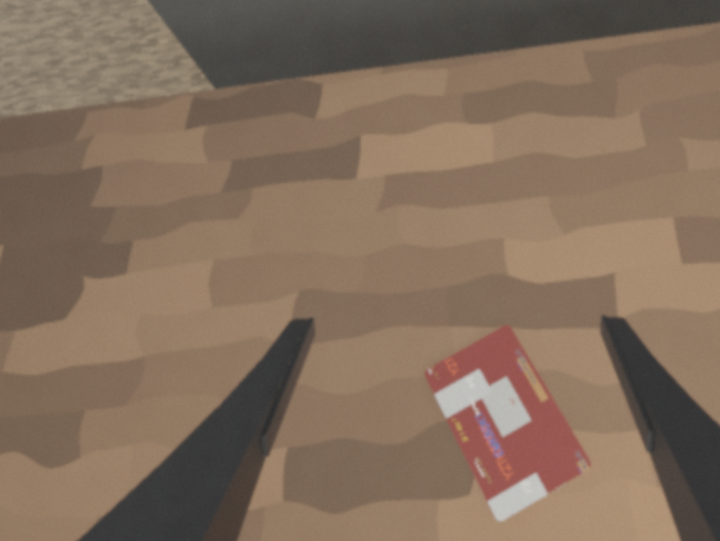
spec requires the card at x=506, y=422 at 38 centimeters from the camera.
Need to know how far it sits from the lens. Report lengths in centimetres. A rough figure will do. 34
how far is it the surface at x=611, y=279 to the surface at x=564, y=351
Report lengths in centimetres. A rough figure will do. 5
